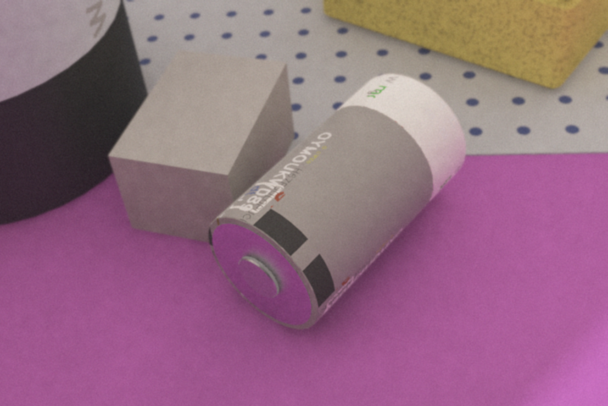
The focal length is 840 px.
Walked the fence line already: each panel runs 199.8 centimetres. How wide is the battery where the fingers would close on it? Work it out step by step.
Depth ~ 19.8 cm
Opposite edges: (294, 149), (389, 244)
Apparent span = sqrt((389 - 294)**2 + (244 - 149)**2) = 134 px
Real span = depth * apparent span / focal length = 19.8 * 134 / 840 = 3.2 cm
